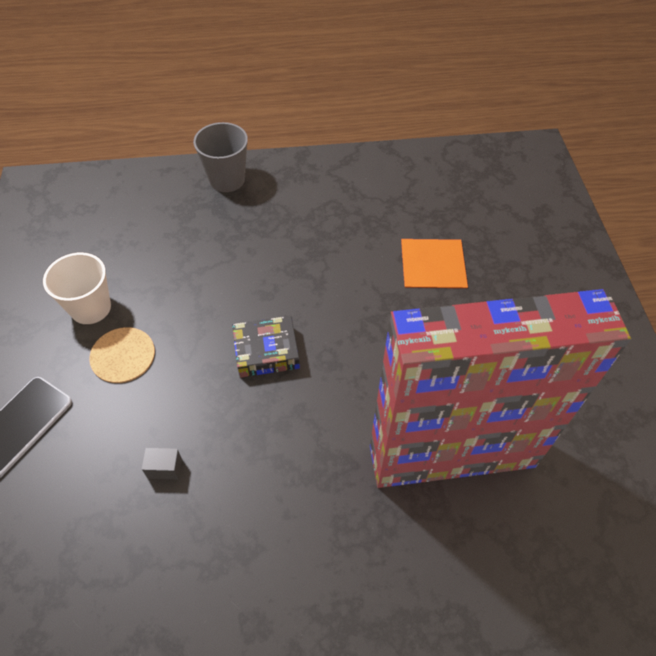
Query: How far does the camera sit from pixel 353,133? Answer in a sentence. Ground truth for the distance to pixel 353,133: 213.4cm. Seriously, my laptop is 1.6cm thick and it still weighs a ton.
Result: Along the camera's viewing axis, pixel 353,133 is 213.4cm out.
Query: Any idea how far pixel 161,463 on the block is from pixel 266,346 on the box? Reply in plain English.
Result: Straight-line distance, pixel 161,463 on the block to pixel 266,346 on the box: 20.6cm.
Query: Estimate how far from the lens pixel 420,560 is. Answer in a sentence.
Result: Relative to the camera, pixel 420,560 sits at a depth of 74.9cm.
